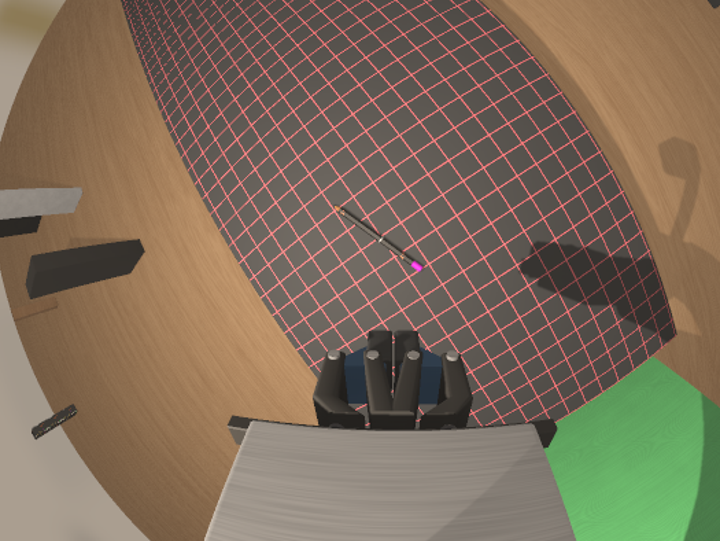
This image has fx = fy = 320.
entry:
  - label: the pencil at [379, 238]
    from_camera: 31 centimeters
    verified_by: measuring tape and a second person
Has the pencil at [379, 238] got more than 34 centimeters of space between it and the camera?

no

